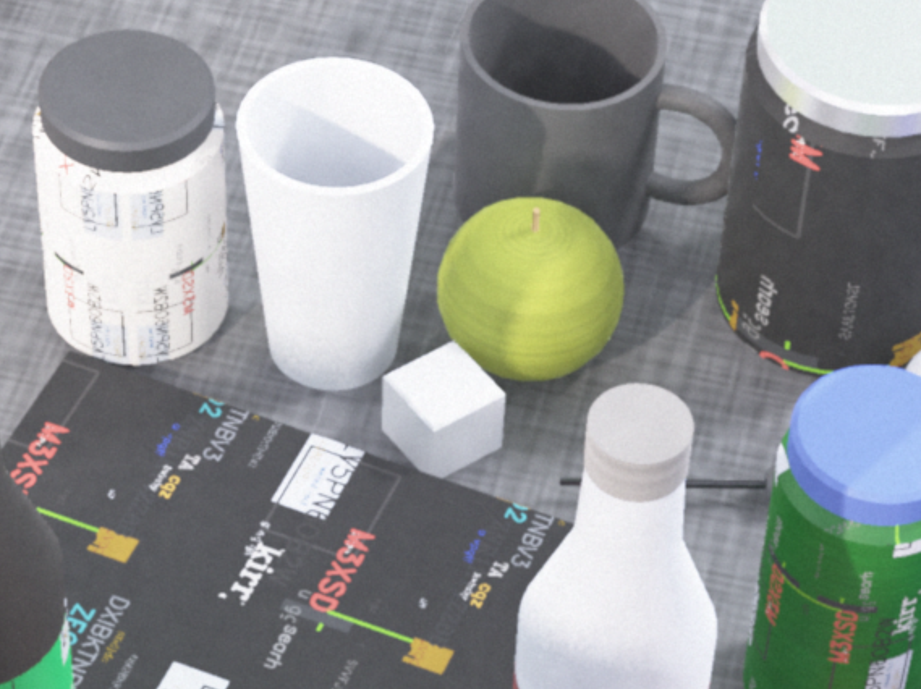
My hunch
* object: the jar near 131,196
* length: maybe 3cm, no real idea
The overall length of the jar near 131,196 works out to 12cm.
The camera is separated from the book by 118cm.
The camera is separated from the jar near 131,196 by 119cm.
